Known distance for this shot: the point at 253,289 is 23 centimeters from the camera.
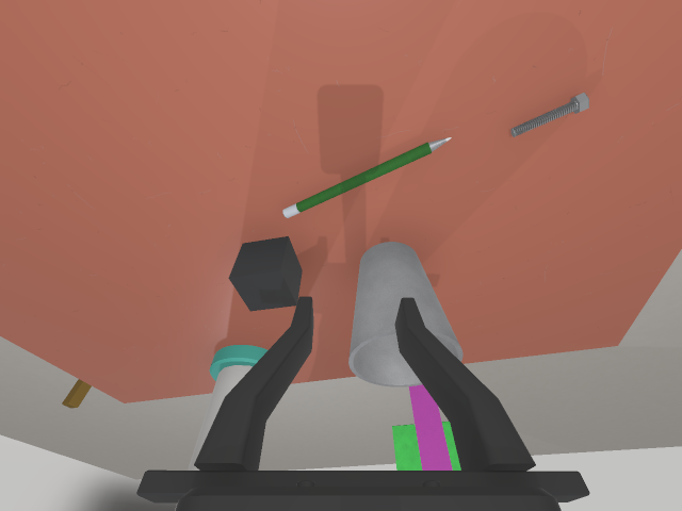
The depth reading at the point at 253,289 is 23 centimeters.
